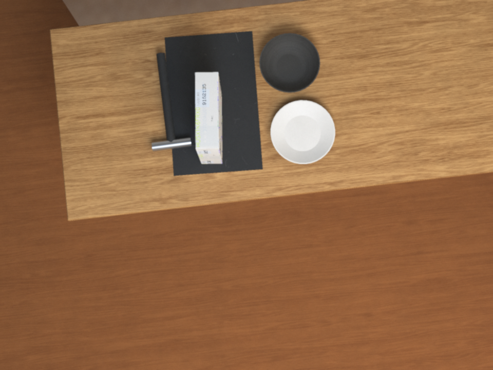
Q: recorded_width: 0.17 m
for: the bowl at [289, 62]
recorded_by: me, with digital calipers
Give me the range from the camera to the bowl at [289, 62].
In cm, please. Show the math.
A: Physical size ≈ 17.0 cm (as stated)
Edges: (268, 41), (311, 84)
Size in the image = sqrt((311 - 268)^2 + (84 - 41)^2) = 61 px
Focal length ≈ 950 px
Depth = focal length * physical size / size in the image = 950 * 17.0 / 61 = 264.8 cm
